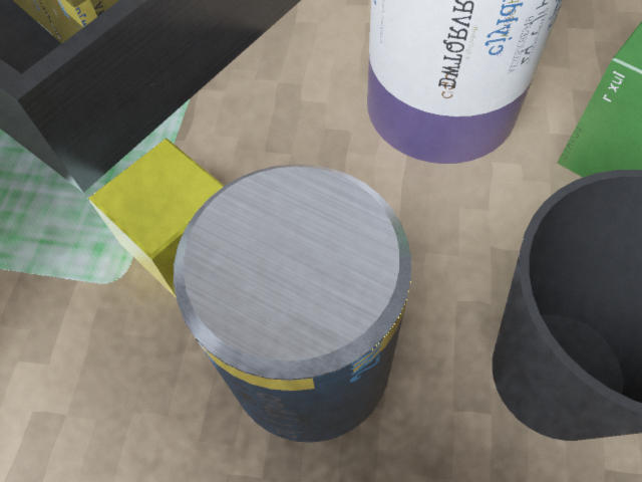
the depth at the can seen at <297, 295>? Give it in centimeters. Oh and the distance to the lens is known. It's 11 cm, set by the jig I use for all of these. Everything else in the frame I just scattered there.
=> 11 cm.
